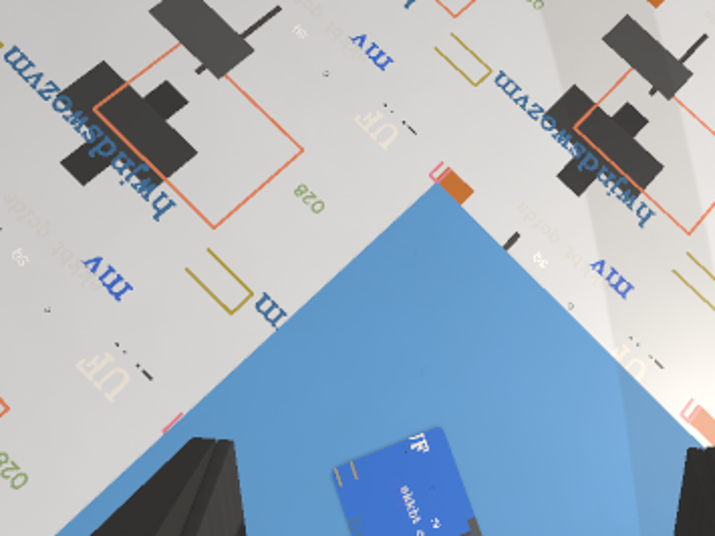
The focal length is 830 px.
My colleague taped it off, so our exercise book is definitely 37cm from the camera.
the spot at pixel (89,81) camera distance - 41cm
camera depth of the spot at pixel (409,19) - 44cm
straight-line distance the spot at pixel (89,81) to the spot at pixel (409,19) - 16cm
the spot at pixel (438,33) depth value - 44cm
